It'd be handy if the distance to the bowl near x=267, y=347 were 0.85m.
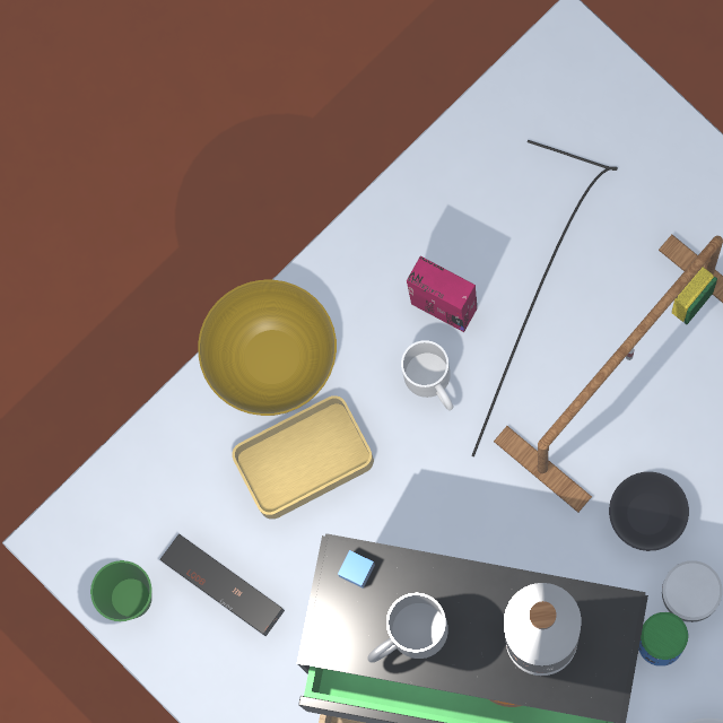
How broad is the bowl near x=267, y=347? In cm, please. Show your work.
Depth ~ 390.7 cm
Edge pixels: (198, 347), (336, 347)
Size in pixels = 336 - 198 = 138 px
Focal length ~ 2720 px
Physical size = depth * size in pixels / focal length = 390.7 * 138 / 2720 = 19.8 cm
